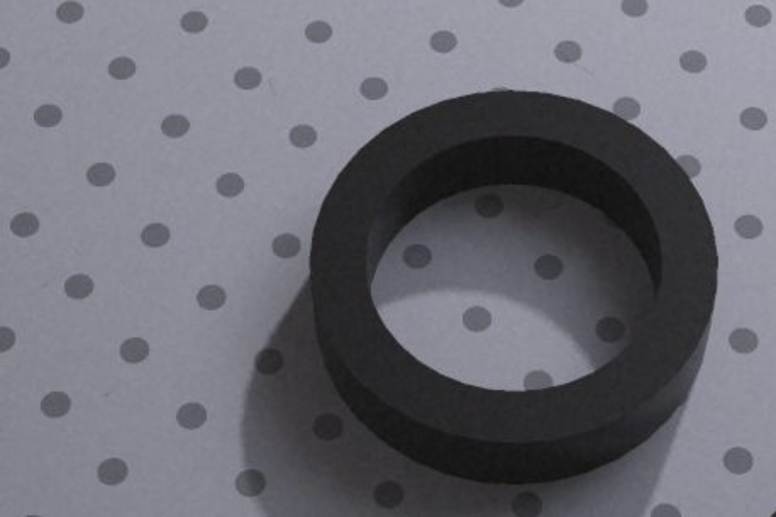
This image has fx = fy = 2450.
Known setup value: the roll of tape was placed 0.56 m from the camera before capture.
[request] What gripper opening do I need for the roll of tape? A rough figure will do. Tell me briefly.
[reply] 0.09 m
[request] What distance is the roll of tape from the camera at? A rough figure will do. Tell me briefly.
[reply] According to the information above, 0.56 m.
